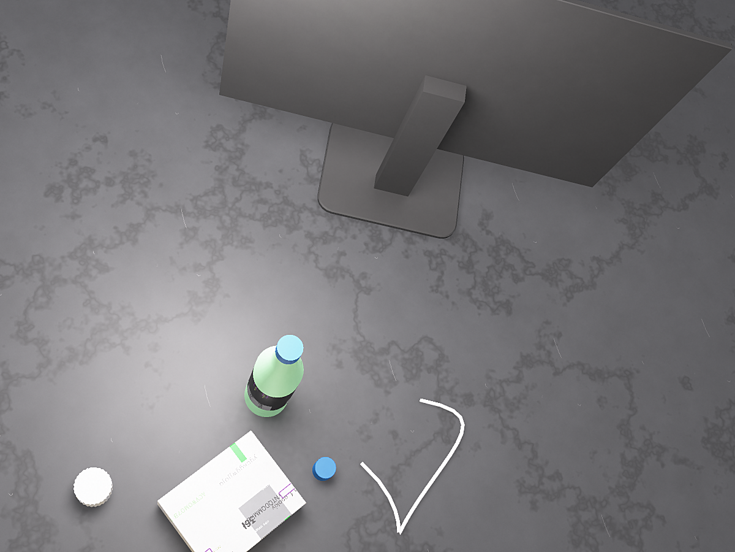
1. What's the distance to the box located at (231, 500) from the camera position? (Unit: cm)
109.7 centimetres
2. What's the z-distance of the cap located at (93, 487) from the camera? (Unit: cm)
107.7 centimetres
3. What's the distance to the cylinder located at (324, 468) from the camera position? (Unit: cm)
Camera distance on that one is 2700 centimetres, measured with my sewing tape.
It looks closer to 115 centimetres, so I'd double-check that 2700 centimetres.
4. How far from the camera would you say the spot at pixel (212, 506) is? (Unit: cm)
108.9 centimetres
